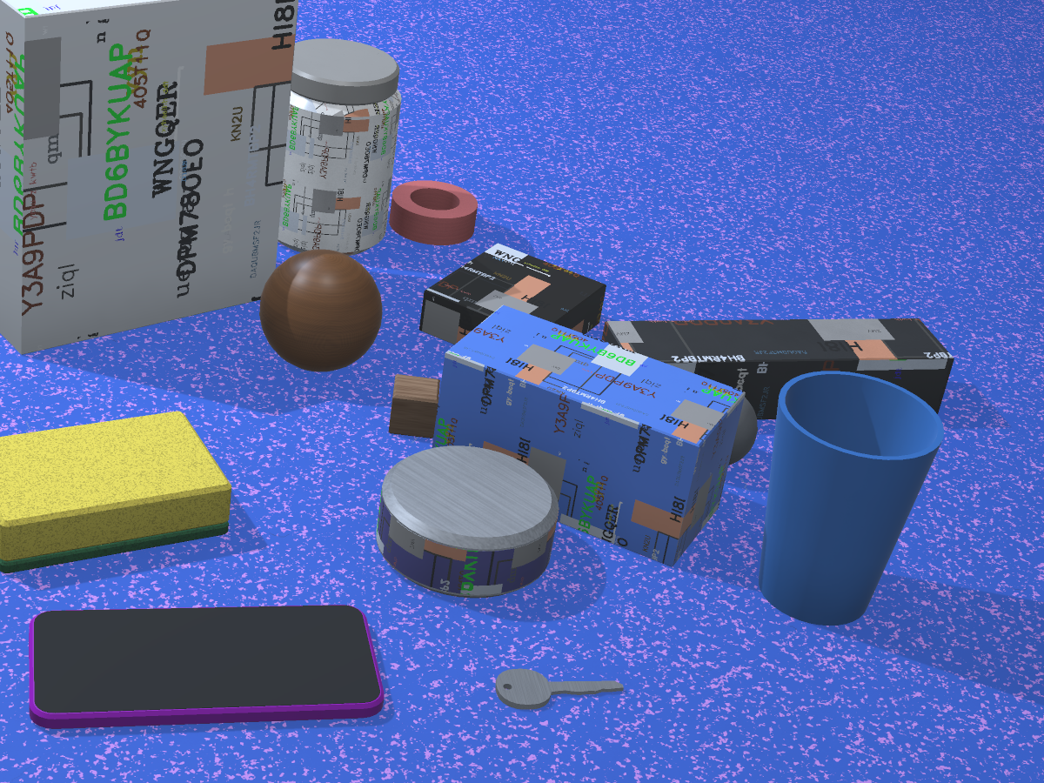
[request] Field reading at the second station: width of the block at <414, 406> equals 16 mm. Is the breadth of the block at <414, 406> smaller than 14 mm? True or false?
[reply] false
